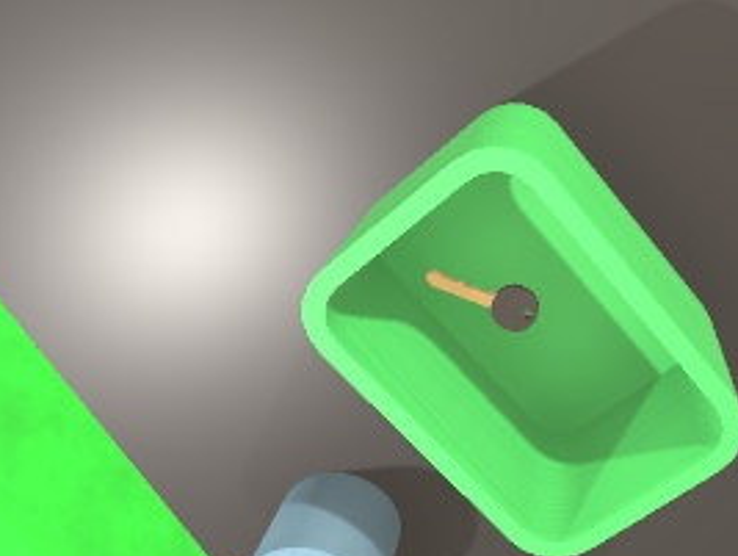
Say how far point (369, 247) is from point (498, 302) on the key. About 8.9 cm
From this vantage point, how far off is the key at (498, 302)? About 32.4 cm
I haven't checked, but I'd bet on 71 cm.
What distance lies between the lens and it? About 32.4 cm
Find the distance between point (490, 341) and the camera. About 33.6 cm
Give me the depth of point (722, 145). About 28.5 cm
